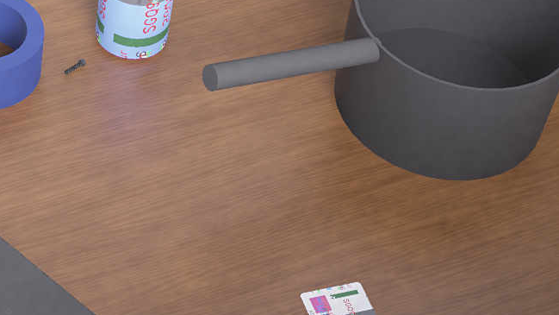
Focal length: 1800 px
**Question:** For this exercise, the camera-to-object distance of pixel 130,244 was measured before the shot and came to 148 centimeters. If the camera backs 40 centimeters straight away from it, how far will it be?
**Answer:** It works out to 188 centimeters.

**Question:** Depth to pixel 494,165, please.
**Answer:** Depth: 159 centimeters.

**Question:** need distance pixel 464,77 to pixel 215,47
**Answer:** 23 centimeters

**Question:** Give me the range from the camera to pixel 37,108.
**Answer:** The camera is 157 centimeters from pixel 37,108.

